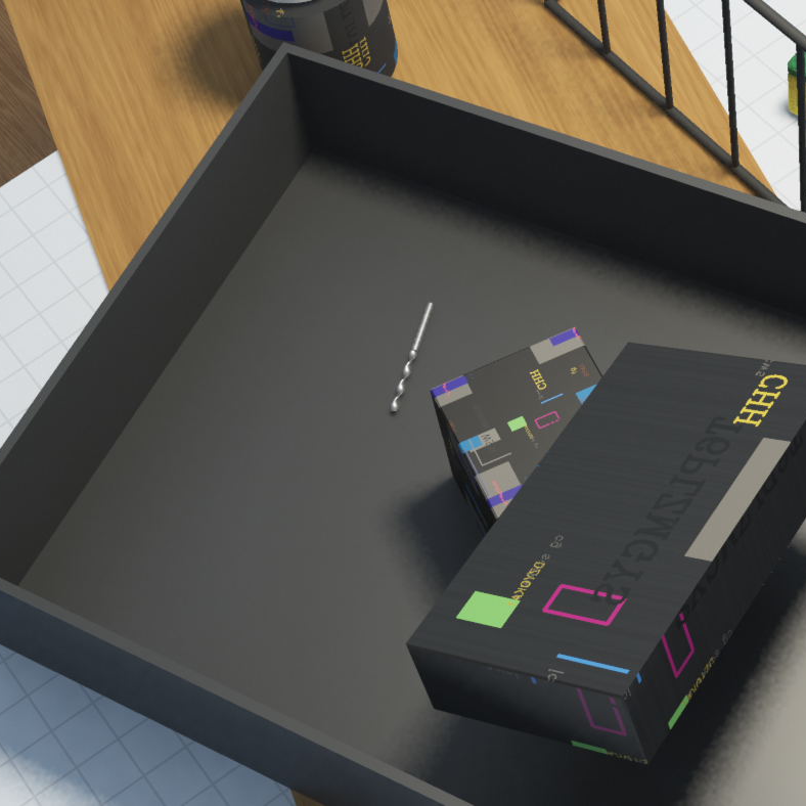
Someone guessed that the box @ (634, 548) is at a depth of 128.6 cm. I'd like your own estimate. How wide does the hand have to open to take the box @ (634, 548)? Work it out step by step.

Distance from the camera ≈ 91.9 cm
Opposite edges: (532, 472), (746, 609)
Apparent size = √((746 − 532)² + (609 − 472)²) = 254 px
Focal length ≈ 2400 px
Real size = distance from the camera × apparent size ÷ focal length = 91.9 × 254 ÷ 2400 = 9.7 cm
